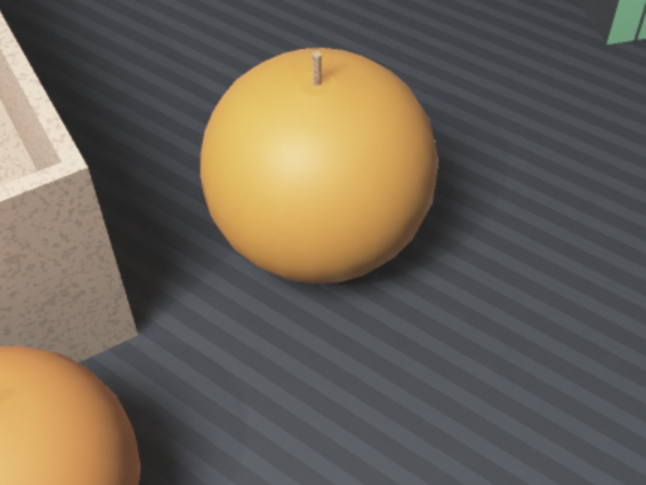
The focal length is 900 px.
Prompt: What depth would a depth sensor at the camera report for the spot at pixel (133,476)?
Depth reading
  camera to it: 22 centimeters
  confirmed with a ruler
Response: 22 centimeters

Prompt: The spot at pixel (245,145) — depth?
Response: 25.4 centimeters

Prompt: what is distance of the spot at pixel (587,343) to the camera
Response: 28.2 centimeters

